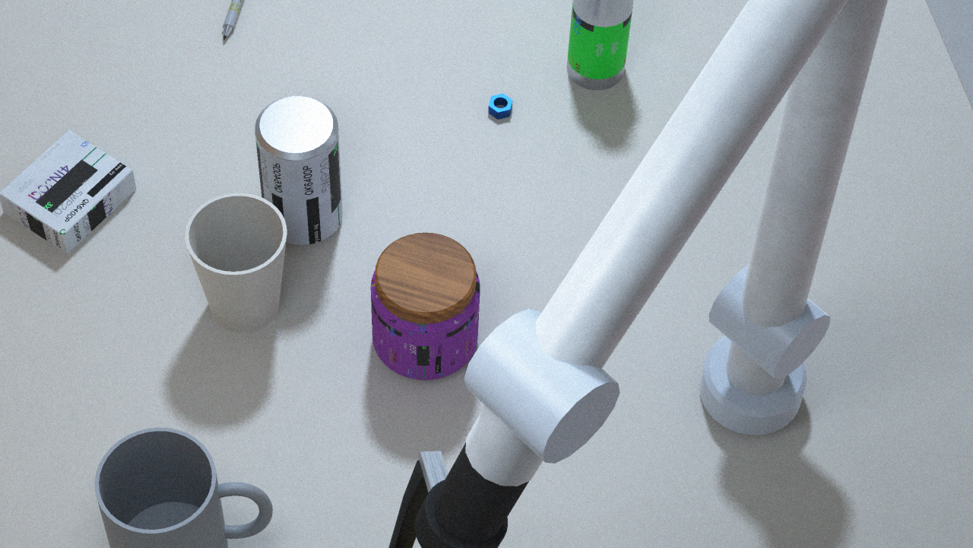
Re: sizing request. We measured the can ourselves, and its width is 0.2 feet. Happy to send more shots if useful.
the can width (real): 0.2 feet.
